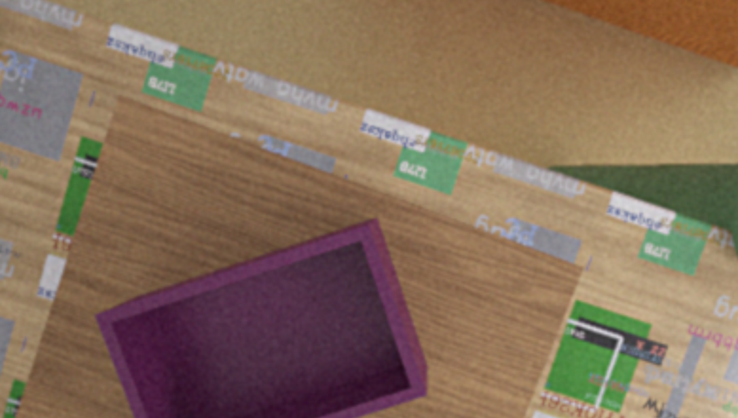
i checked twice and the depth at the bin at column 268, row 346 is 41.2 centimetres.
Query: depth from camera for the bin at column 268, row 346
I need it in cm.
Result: 41.2 cm
